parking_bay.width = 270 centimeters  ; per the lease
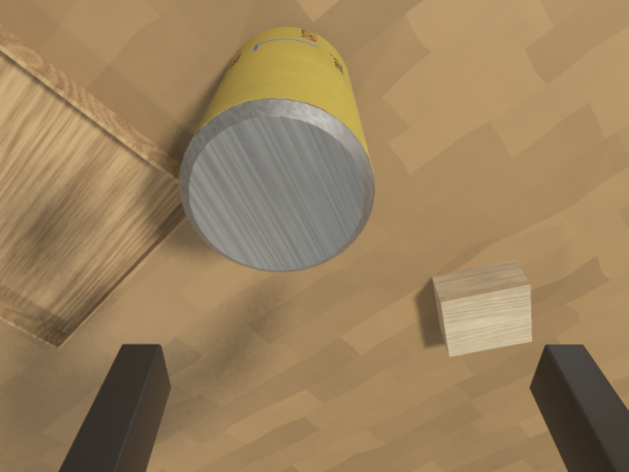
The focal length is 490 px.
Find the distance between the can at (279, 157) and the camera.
approximately 15.4 centimeters
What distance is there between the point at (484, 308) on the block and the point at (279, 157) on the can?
approximately 21.5 centimeters
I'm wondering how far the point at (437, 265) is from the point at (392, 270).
approximately 3 centimeters
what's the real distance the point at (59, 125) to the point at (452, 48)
approximately 21.6 centimeters
